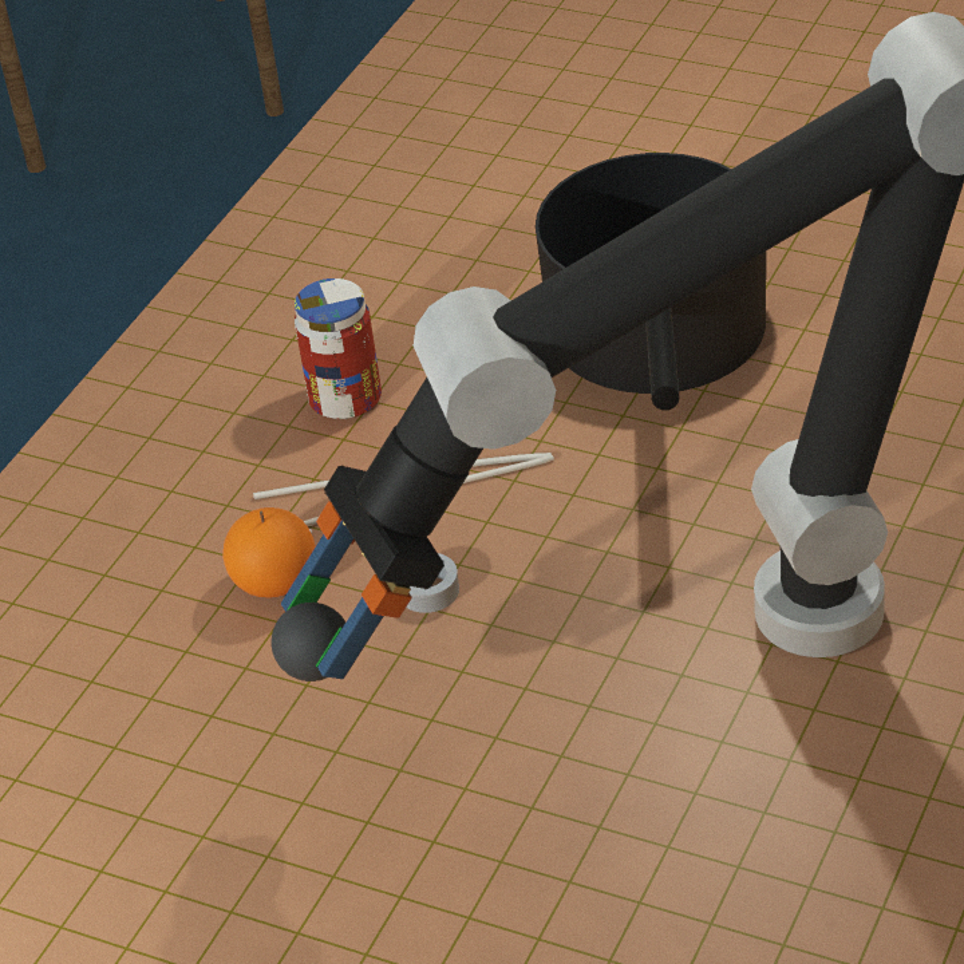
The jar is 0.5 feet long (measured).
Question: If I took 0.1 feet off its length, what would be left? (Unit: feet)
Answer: It works out to 0.4 feet.

